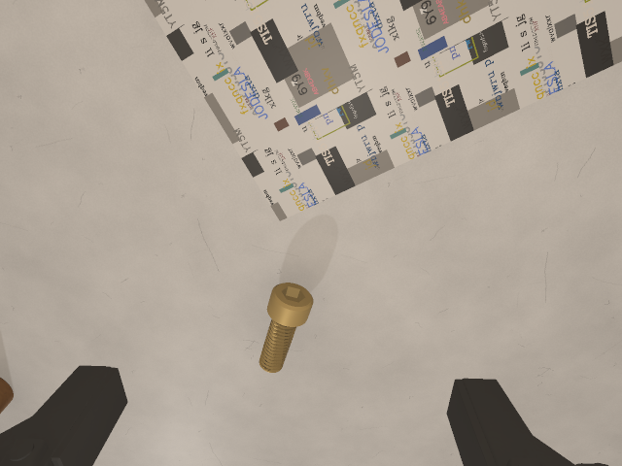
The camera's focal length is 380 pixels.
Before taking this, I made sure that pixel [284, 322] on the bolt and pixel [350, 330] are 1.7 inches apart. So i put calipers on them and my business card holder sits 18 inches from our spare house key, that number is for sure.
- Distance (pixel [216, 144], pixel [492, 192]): 4.6 inches.
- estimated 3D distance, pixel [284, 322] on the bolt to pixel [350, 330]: 1.7 inches.
